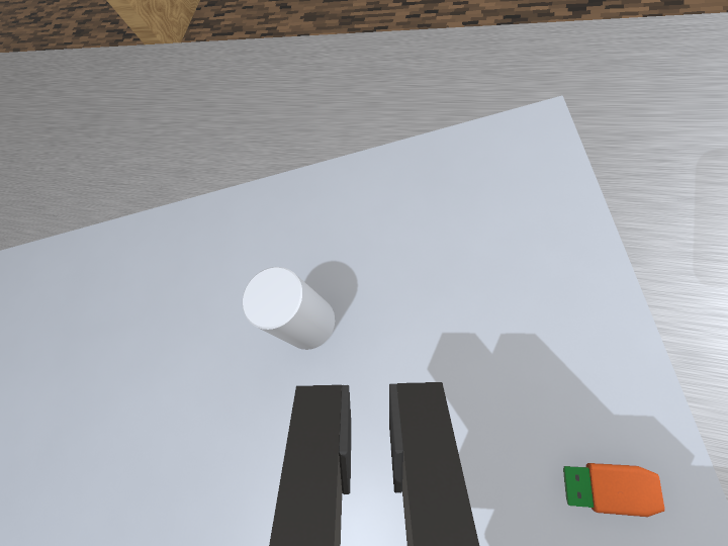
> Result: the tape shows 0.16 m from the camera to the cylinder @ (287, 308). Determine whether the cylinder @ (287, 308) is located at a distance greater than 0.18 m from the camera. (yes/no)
no
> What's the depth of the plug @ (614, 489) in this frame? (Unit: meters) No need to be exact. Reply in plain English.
Depth: 0.14 m.
